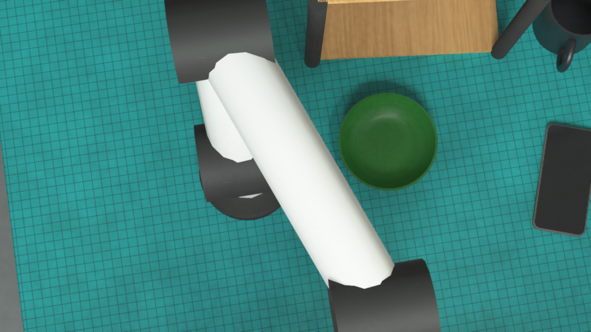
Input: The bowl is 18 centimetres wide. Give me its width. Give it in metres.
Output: 0.18 meters
